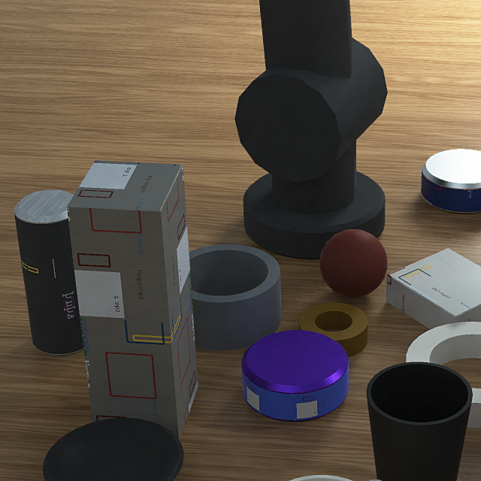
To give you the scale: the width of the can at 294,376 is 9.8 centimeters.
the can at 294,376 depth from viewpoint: 122.9 centimeters
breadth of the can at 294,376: 9.8 centimeters
